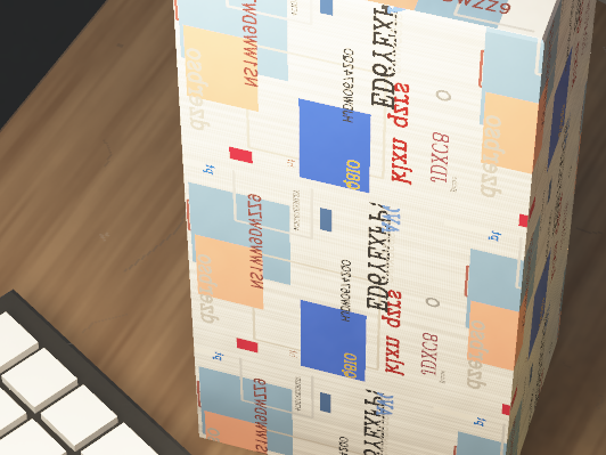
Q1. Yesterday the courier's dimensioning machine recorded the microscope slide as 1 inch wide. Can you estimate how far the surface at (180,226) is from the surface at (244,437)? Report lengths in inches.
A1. Roughly 3.7 inches

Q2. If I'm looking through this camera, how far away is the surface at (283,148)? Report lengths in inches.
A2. Roughly 25 inches

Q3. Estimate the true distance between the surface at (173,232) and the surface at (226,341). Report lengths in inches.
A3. Roughly 4 inches

